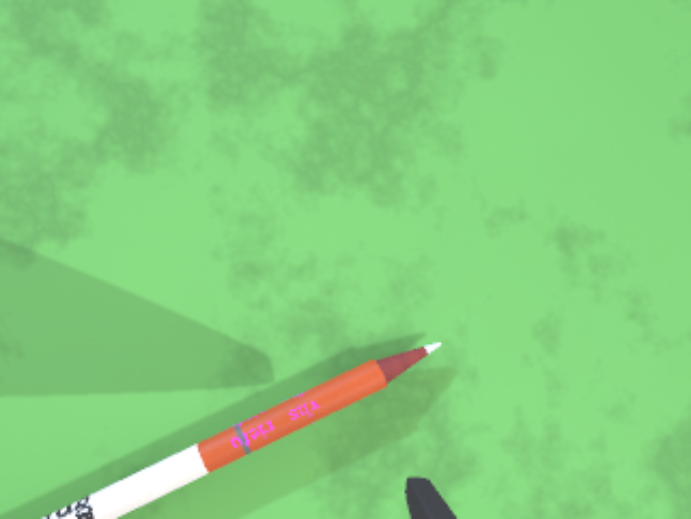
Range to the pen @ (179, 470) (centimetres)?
12.7 centimetres.
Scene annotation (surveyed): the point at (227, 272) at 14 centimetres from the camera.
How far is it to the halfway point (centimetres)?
7 centimetres.
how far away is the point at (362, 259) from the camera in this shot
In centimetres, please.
14.7 centimetres.
